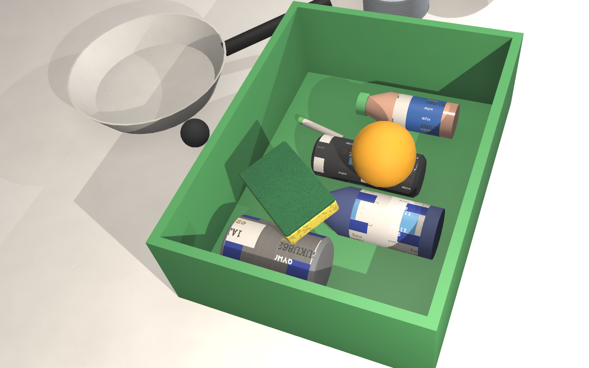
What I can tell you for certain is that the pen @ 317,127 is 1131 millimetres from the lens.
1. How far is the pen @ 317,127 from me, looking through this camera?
1131 millimetres.
